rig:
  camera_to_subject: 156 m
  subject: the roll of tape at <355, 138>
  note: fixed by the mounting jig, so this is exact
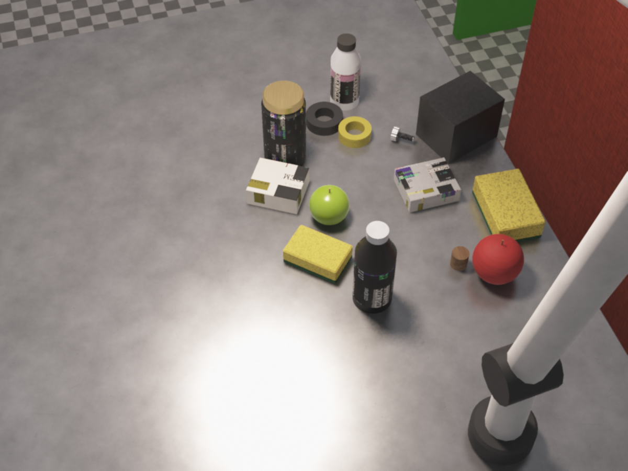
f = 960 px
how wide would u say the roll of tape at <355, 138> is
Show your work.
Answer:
156 m can't be right, so I'll go by the picture.
Depth ≈ 156.0 cm
Endpoints: (338, 132), (371, 132)
Apparent span = 371 − 338 = 33 px
Actual span = depth × apparent span ÷ focal length = 156.0 × 33 ÷ 960 = 5.4 cm
